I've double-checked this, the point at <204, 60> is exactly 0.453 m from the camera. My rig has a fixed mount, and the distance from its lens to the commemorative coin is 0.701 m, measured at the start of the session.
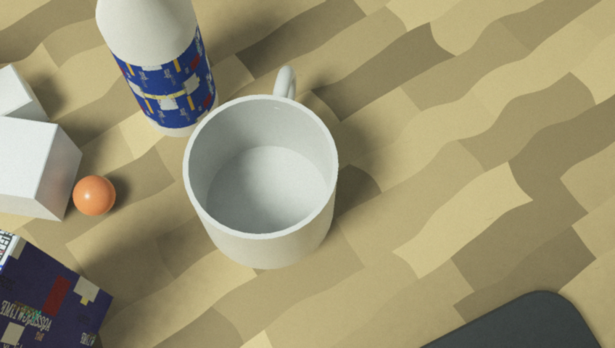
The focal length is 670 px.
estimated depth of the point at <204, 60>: 0.453 m
